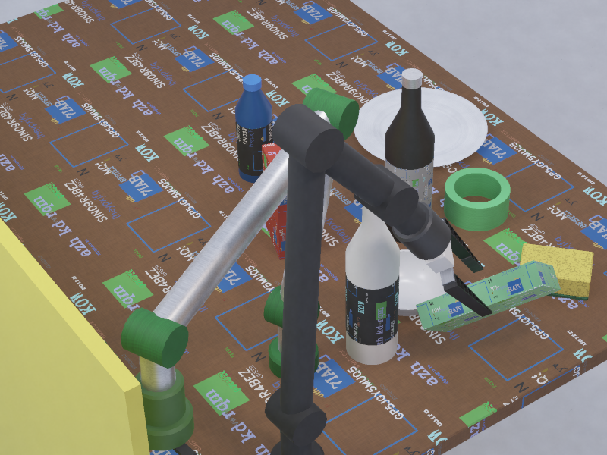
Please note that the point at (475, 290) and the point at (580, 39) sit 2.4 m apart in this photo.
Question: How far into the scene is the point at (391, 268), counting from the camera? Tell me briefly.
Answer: 2.05 m.

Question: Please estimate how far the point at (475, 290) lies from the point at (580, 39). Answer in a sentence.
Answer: It comes to 2.4 m.

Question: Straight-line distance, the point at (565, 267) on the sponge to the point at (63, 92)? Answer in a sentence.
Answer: I get 1 m.

